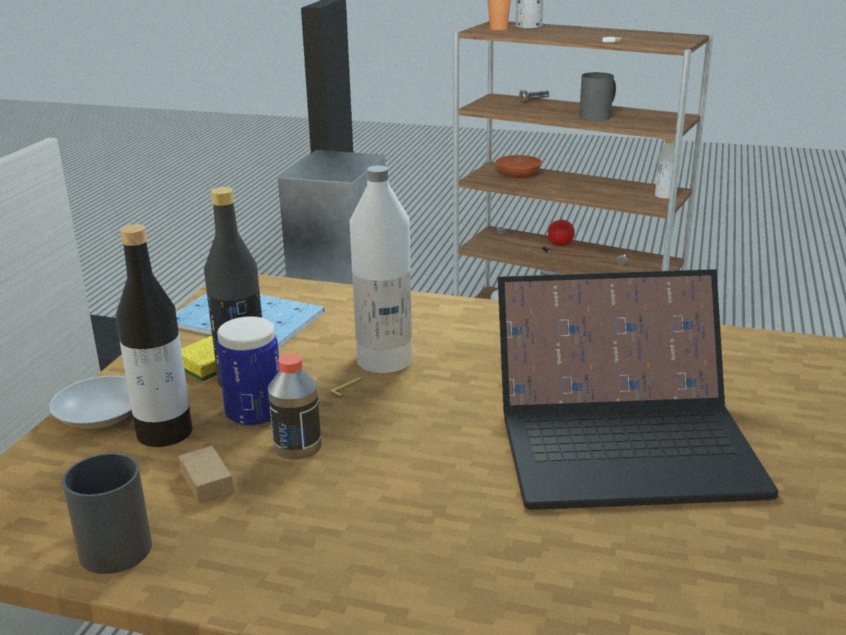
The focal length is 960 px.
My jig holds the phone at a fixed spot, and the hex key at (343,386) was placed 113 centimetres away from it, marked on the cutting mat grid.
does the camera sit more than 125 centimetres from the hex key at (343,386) No
